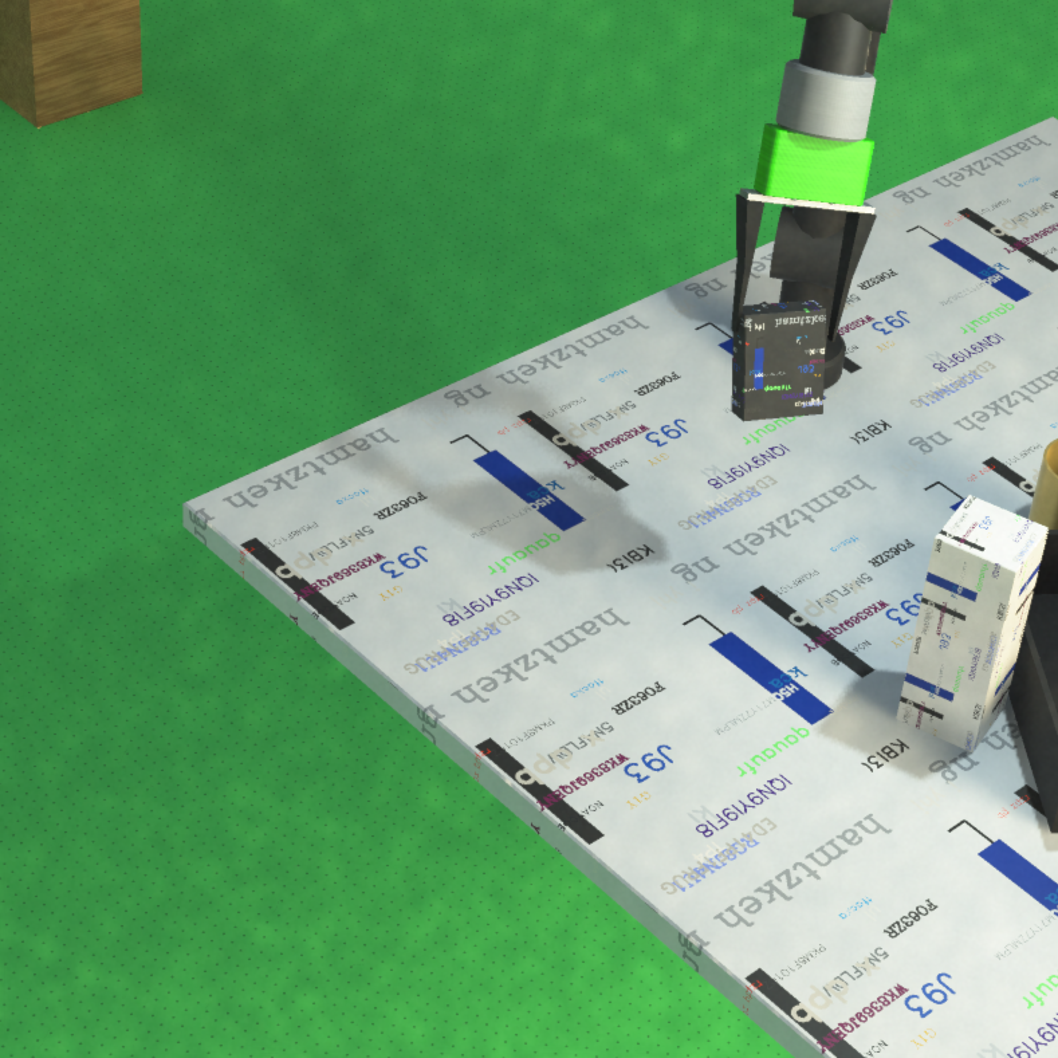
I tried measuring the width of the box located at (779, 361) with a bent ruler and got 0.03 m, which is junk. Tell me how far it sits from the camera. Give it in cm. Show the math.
Real span: about 7.8 cm
Opposite edges: (732, 360), (824, 360)
Apparent span = 824 - 732 = 92 px
Focal length: about 2610 px
Depth = focal length * real span / apparent span = 2610 * 7.8 / 92 = 221.3 cm
